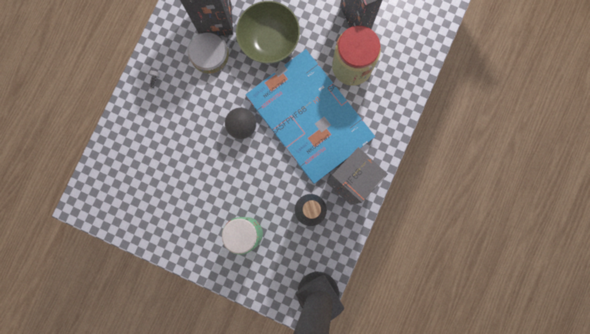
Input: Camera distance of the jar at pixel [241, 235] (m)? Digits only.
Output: 0.929
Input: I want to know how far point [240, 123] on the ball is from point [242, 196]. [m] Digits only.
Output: 0.16
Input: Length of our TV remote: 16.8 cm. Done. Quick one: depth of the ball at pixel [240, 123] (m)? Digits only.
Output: 1.015
